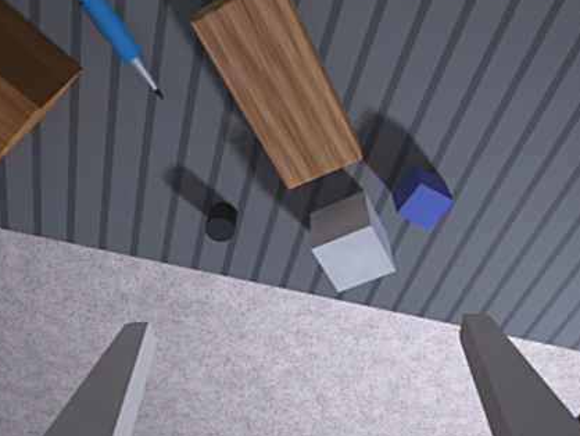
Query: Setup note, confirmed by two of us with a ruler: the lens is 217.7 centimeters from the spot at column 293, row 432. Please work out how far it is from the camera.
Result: 217.7 centimeters
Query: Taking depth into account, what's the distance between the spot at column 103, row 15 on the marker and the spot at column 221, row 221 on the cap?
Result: 16.6 centimeters
